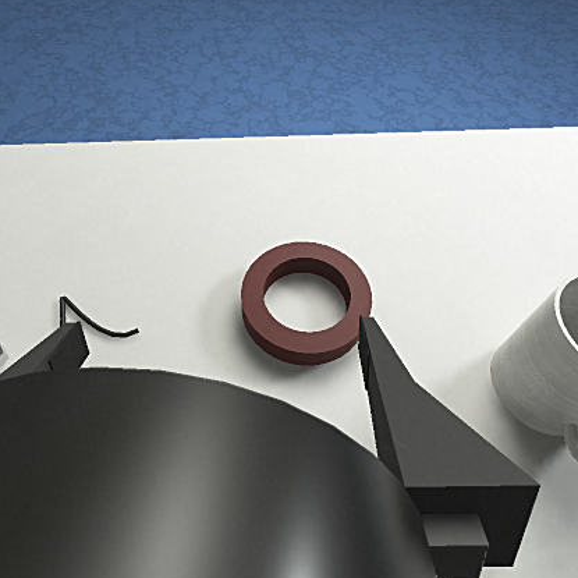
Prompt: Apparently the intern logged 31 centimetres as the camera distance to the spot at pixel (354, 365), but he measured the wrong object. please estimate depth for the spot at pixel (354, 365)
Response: The depth is 38.1 centimetres.

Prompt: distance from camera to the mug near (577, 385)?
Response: The depth is 29.7 centimetres.

